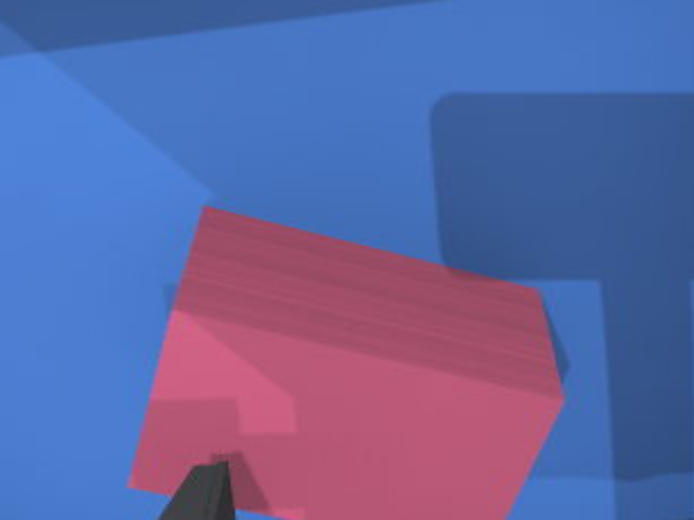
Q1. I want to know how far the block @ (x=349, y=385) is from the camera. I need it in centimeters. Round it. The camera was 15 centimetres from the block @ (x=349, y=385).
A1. 15 centimetres.

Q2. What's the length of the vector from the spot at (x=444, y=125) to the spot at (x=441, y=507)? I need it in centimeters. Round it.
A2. 6 centimetres.

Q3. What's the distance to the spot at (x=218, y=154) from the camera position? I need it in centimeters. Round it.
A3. 16 centimetres.

